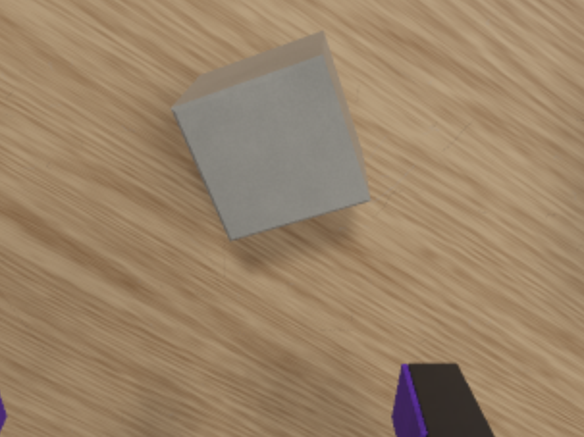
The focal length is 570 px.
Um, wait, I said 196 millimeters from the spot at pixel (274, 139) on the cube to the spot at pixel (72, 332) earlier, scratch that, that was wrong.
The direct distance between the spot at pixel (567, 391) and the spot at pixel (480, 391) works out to 39 millimeters.
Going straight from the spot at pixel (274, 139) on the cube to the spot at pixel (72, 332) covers 166 millimeters.
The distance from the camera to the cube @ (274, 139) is 178 millimeters.
